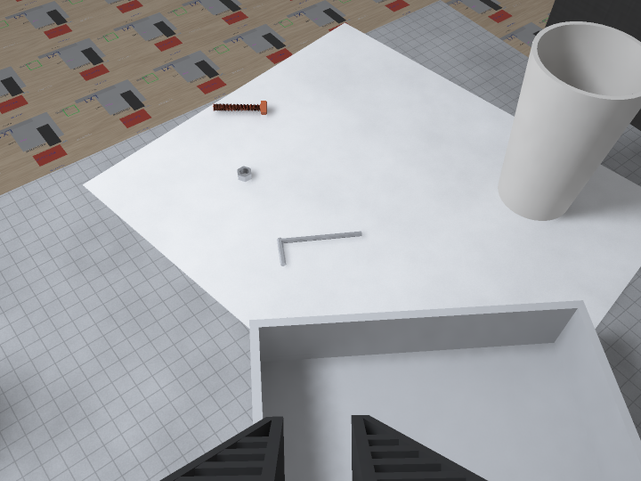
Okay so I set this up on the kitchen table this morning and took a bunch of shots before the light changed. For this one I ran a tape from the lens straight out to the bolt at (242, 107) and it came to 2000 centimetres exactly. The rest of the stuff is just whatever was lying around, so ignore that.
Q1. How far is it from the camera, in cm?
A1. 2000 centimetres can't be right. It looks like about 48.9 centimetres.

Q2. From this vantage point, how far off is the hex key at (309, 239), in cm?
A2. 41.8 centimetres.

